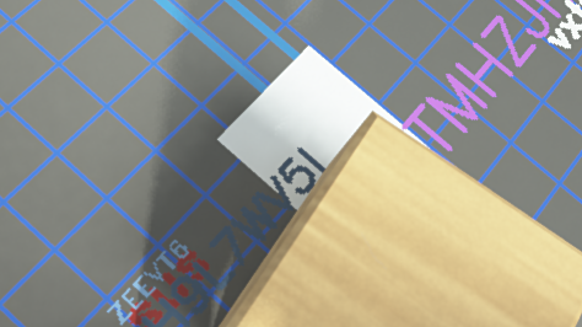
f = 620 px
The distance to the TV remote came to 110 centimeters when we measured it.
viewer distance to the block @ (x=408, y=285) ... 8.5 centimeters
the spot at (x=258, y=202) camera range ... 11.6 centimeters
